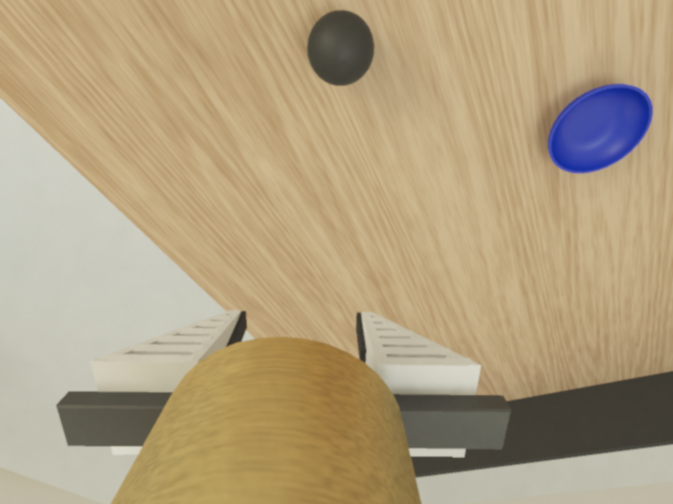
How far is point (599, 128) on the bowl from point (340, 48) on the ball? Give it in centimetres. 33
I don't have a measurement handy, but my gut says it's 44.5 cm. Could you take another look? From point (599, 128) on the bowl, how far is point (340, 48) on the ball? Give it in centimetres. 33
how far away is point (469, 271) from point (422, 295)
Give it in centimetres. 9
